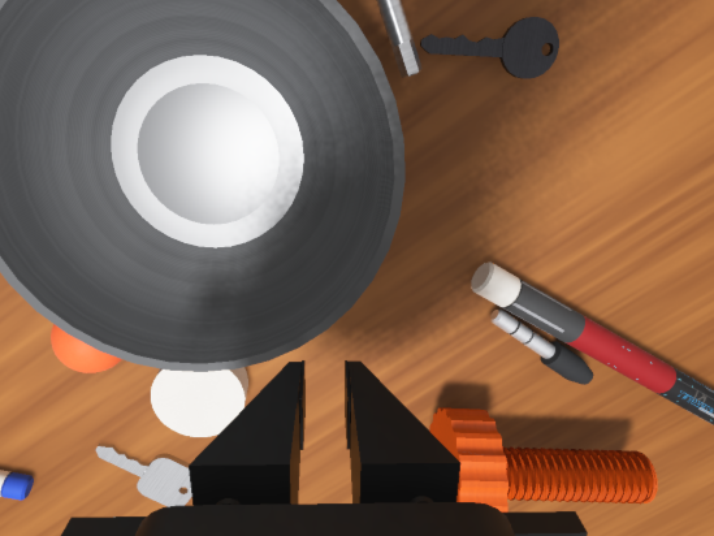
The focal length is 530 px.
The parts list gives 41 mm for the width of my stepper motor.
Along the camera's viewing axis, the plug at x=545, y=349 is 209 mm out.
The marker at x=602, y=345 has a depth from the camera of 206 mm.
